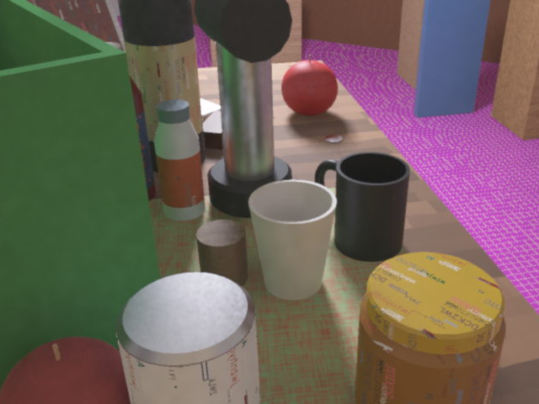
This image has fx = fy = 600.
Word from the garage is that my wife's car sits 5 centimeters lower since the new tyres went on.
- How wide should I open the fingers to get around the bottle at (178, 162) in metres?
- Roughly 0.042 m
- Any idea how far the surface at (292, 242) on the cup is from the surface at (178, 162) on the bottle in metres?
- Roughly 0.174 m
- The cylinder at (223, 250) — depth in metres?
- Roughly 0.487 m
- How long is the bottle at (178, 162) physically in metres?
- Roughly 0.121 m
